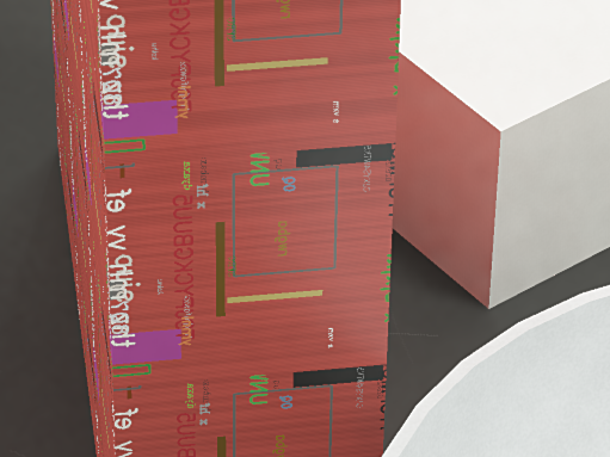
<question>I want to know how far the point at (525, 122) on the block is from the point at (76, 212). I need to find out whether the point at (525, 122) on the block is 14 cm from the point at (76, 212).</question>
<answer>11.1 cm</answer>
